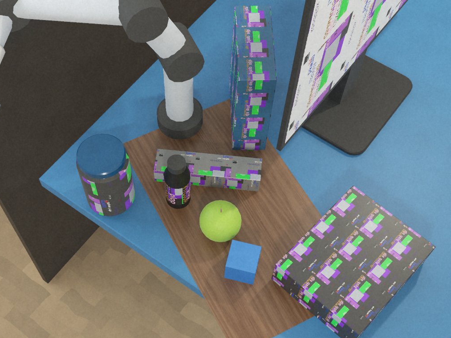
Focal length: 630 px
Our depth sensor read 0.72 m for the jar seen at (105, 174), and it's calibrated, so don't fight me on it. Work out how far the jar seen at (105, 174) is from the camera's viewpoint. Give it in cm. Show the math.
Distance from the camera ~ 72.0 cm (given)
There's nothing to calculate: the depth is 72.0 cm.
